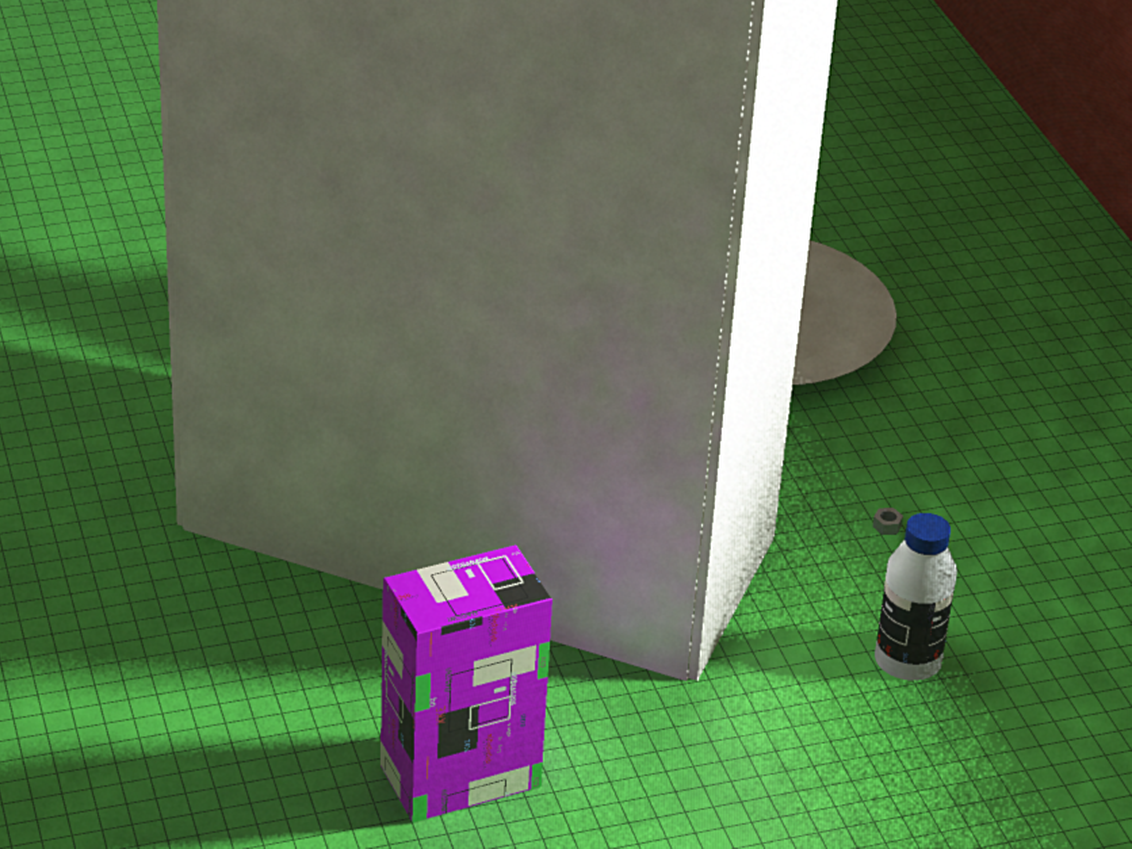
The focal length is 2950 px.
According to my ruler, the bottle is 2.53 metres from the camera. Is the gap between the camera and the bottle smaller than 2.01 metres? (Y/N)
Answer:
N
